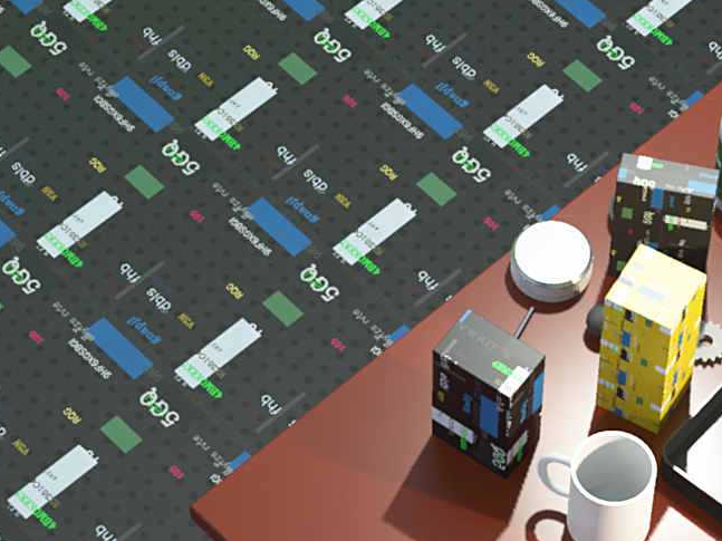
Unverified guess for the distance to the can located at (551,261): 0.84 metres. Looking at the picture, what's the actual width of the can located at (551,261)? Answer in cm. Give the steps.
Distance from the camera ≈ 330.5 cm
Edge pixels: (511, 261), (591, 261)
Size in the image = 591 − 511 = 80 px
Focal length ≈ 3190 px
Real size = distance from the camera × size in the image ÷ focal length = 330.5 × 80 ÷ 3190 = 8.3 cm
